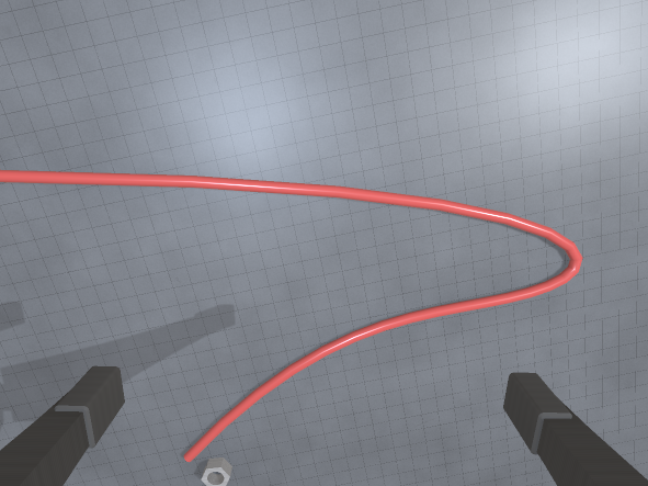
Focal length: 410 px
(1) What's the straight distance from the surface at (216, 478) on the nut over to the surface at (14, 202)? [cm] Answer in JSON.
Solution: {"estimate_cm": 20.3}
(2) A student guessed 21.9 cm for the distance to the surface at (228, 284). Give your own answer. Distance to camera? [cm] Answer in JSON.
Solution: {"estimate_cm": 23.2}
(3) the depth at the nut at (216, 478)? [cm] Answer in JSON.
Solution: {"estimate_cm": 26.2}
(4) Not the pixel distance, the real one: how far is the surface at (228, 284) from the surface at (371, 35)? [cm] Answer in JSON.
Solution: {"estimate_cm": 15}
